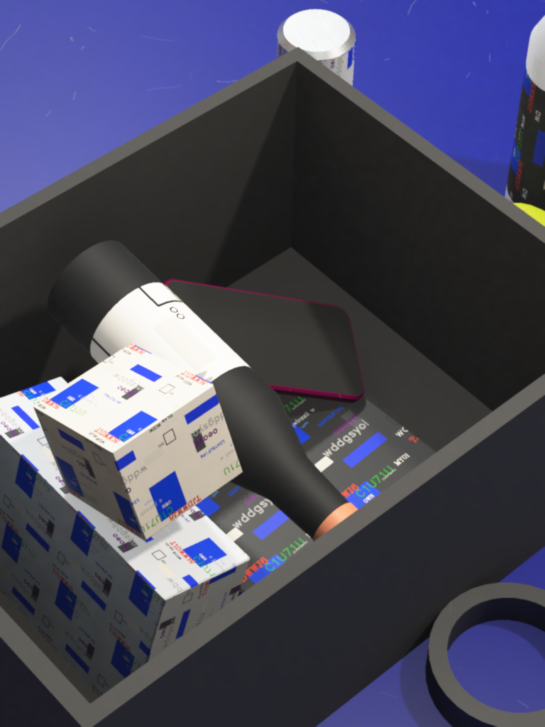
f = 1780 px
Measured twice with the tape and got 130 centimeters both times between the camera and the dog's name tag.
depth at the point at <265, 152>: 116 centimeters
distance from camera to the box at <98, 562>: 95.6 centimeters
